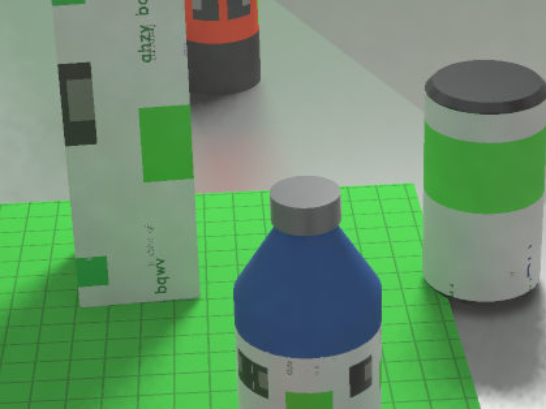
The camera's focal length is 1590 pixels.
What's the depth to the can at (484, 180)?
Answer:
I'd estimate 837mm.
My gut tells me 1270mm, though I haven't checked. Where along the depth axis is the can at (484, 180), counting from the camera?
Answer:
It's roughly 837mm from the lens.
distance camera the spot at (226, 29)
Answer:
Approximately 1120mm.
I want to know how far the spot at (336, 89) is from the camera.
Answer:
Roughly 1147mm from the viewpoint.
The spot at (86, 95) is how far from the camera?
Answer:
Looks like 828mm.
